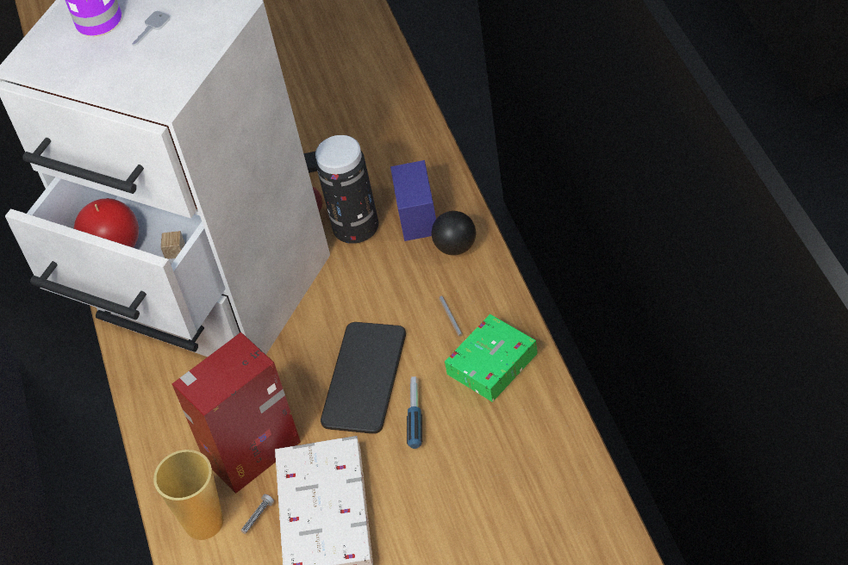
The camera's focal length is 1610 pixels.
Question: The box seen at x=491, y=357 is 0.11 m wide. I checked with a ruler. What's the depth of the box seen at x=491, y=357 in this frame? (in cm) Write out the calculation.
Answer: Physical size = 11.0 cm (from the question)
Edge pixels: (465, 385), (516, 330)
Size in pixels = sqrt((516 - 465)**2 + (385 - 330)**2) = 75 px
Distance = focal length * physical size / size in pixels = 1610 * 11.0 / 75 = 236.1 cm
